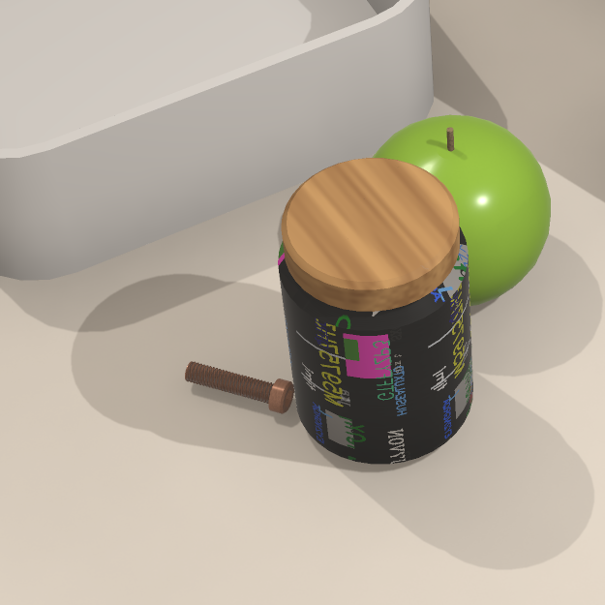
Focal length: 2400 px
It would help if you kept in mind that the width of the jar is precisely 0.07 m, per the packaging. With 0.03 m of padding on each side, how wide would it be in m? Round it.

0.13

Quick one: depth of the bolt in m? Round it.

0.97

